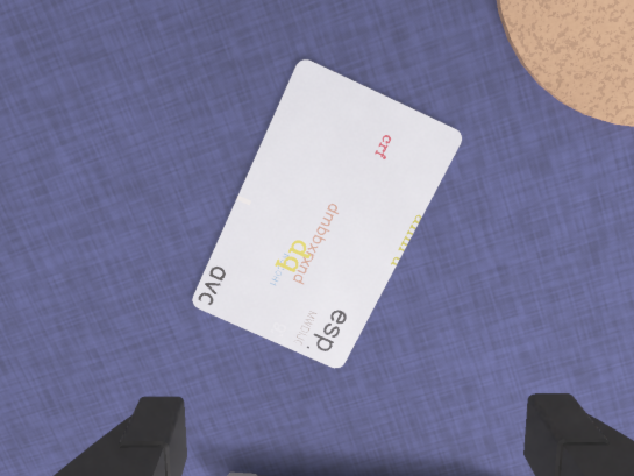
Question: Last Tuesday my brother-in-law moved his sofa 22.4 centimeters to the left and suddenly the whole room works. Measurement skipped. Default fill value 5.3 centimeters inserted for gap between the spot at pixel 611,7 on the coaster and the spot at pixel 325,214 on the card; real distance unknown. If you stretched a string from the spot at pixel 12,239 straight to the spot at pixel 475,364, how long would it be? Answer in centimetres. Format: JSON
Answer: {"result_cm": 15.5}

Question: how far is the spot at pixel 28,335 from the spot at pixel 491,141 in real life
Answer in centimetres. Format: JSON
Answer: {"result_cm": 16.2}

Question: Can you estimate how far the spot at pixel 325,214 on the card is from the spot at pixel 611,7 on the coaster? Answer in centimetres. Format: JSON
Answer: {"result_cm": 9.9}

